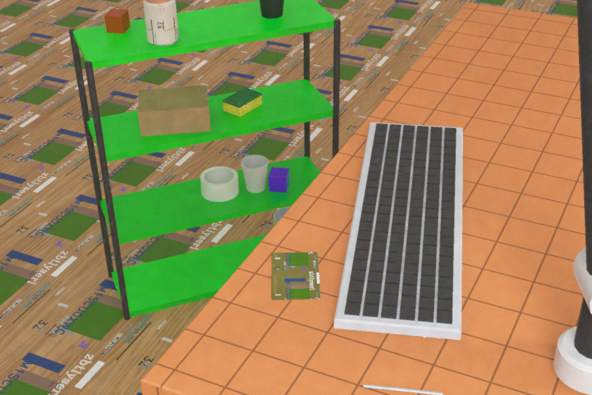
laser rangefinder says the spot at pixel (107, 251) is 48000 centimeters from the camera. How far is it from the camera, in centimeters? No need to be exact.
Roughly 246 centimeters. The 48000 centimeters figure must have the wrong number or unit.

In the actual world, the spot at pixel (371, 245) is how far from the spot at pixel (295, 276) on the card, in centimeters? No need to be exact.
Roughly 10 centimeters.

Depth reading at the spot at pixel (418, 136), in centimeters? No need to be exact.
Roughly 127 centimeters.

